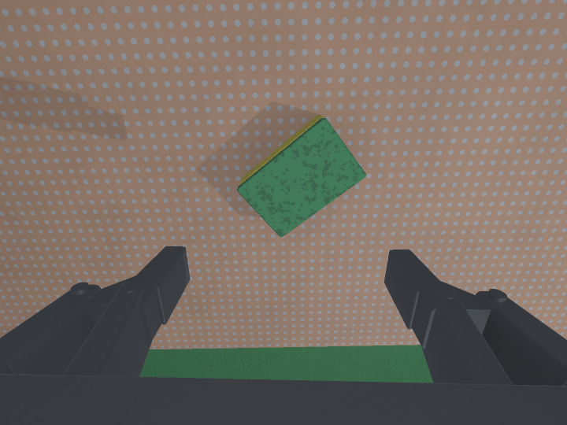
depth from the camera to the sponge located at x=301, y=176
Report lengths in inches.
approx. 8.4 inches
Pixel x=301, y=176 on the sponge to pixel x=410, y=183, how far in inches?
approx. 4.2 inches
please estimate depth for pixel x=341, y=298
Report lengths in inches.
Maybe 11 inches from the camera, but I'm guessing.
approx. 11.9 inches
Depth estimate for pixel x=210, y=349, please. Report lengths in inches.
approx. 59.8 inches
